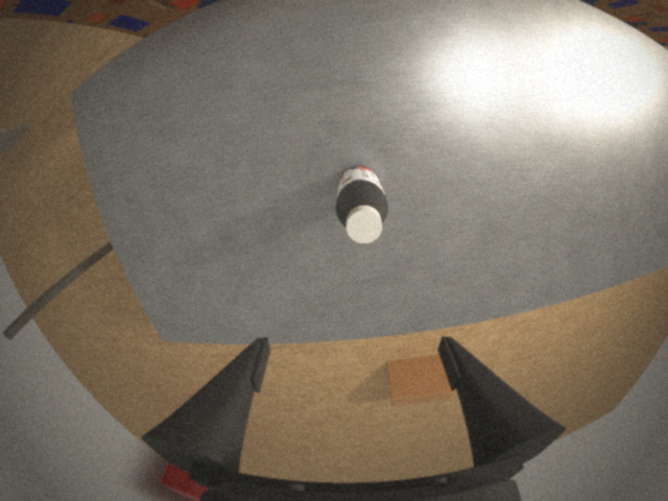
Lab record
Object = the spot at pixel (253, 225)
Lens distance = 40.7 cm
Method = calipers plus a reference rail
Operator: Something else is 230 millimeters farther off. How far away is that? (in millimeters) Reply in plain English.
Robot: Going by the figure you gave, it's 637 millimeters.
